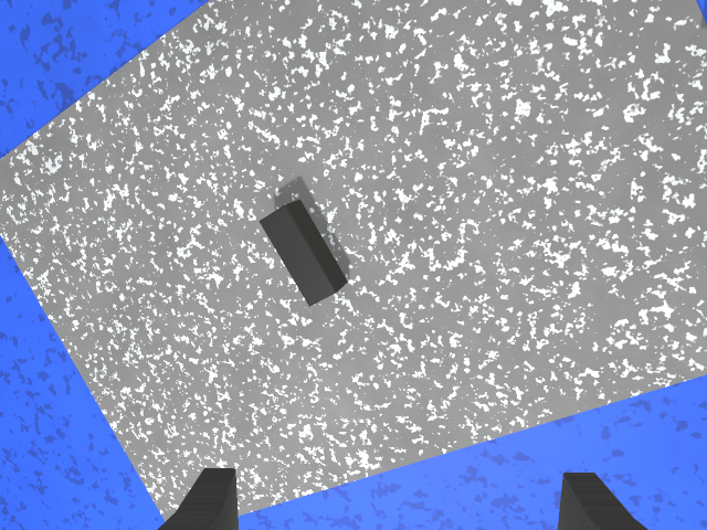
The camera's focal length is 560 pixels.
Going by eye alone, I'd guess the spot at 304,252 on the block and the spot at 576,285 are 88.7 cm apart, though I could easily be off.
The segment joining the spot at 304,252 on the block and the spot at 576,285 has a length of 16.6 cm.
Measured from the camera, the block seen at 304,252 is 35 cm away.
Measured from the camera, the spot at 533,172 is 32.4 cm away.
